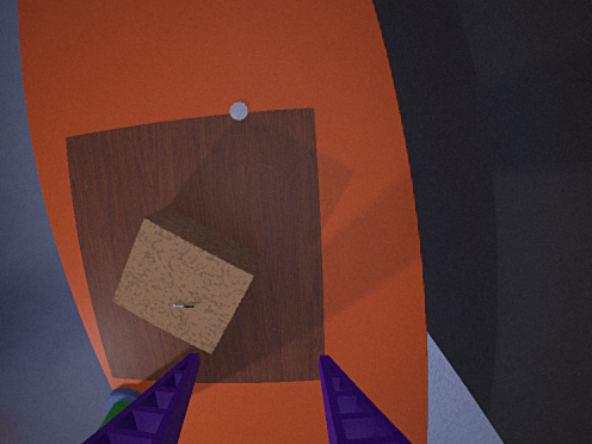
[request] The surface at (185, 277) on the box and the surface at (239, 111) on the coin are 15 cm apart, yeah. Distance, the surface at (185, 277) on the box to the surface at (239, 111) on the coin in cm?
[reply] 15 cm
